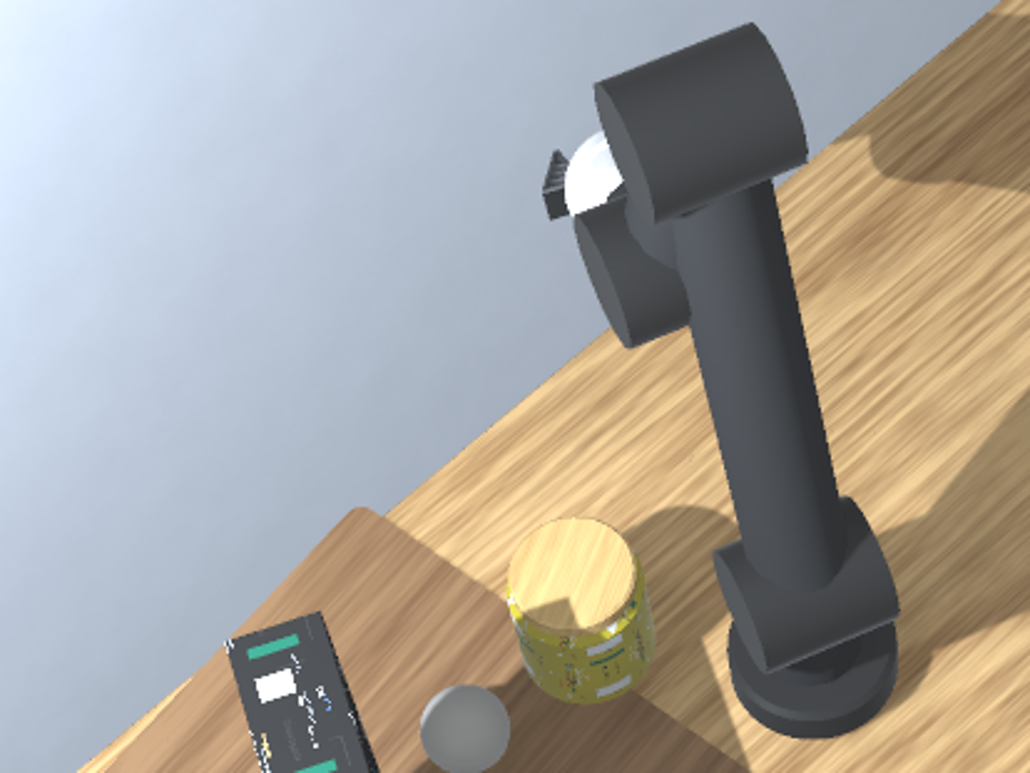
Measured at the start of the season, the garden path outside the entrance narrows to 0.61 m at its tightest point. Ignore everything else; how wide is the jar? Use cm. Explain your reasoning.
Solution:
Distance from the camera ~ 209.7 cm
Opposite edges: (514, 623), (649, 596)
Apparent span = sqrt((649 - 514)**2 + (623 - 596)**2) = 138 px
Focal length ~ 3390 px
Real span = distance from the camera * apparent span / focal length = 209.7 * 138 / 3390 = 8.5 cm
